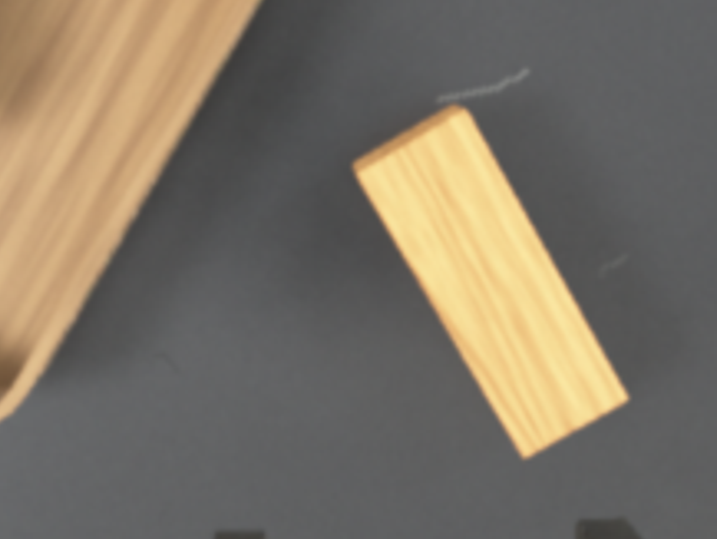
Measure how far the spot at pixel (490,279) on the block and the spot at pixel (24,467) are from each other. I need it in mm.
107
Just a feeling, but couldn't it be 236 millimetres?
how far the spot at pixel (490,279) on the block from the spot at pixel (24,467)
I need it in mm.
107
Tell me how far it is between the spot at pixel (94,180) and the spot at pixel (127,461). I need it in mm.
61
